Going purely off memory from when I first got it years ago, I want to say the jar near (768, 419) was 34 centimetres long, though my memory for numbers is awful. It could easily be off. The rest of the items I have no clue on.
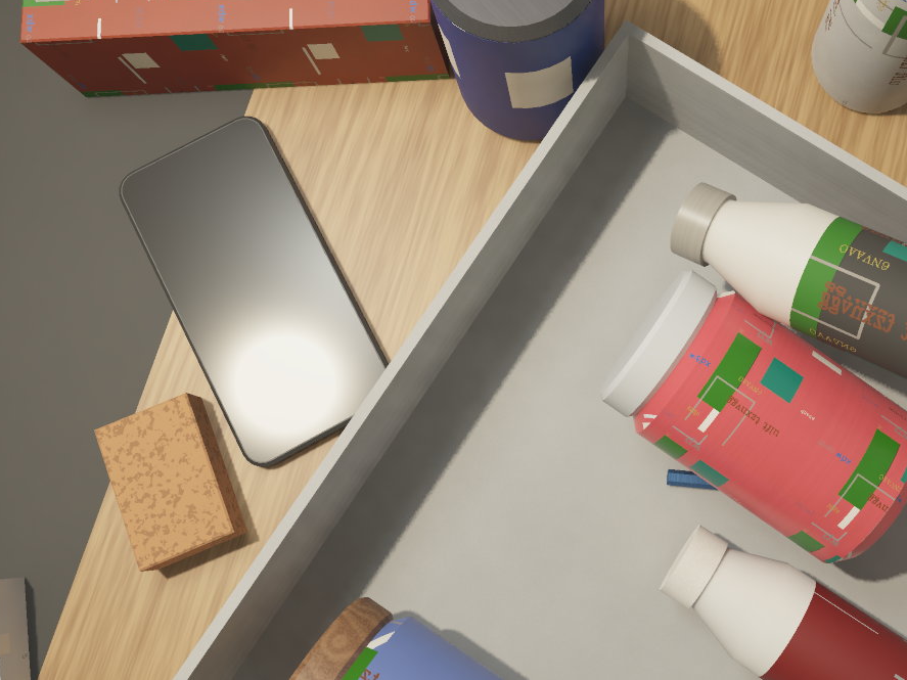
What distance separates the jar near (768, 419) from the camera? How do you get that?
True span ~ 11.5 cm
Edges: (638, 329), (900, 511)
Span in the image = sqrt((900 - 638)**2 + (511 - 329)**2) = 319 px
Focal length ~ 1230 px
Distance from the camera = focal length * true span / span in the image = 1230 * 11.5 / 319 = 44.3 cm
